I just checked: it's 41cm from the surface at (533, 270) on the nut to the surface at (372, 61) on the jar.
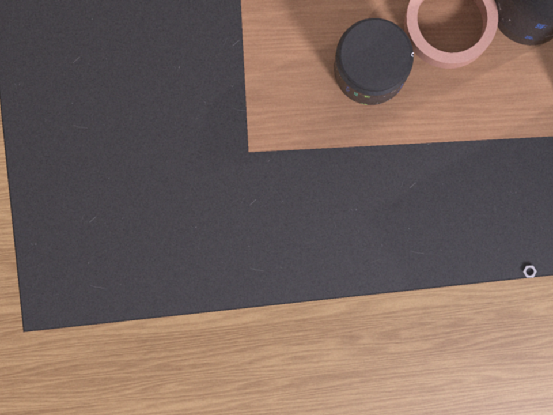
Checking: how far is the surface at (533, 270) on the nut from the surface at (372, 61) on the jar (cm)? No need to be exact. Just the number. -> 41
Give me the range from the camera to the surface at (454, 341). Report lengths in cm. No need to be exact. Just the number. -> 363
